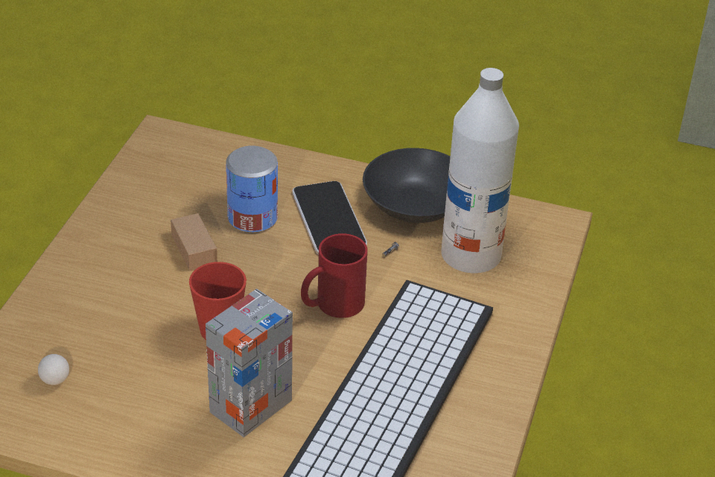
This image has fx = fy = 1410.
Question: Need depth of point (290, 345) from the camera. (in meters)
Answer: 1.75 m

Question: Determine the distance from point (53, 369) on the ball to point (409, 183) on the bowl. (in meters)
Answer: 0.64 m

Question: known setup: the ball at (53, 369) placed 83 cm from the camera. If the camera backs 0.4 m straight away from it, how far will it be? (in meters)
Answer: 1.23 m

